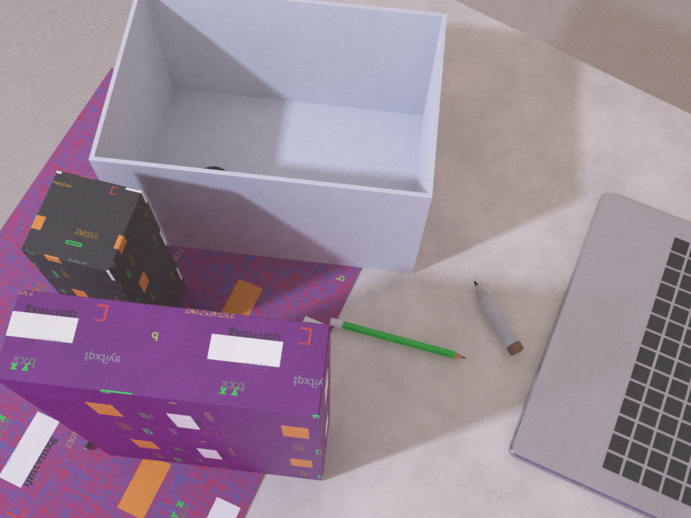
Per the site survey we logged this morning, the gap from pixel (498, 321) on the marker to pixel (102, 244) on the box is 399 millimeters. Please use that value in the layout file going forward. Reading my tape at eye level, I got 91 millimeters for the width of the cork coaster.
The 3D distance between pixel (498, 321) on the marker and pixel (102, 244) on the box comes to 399 millimeters.
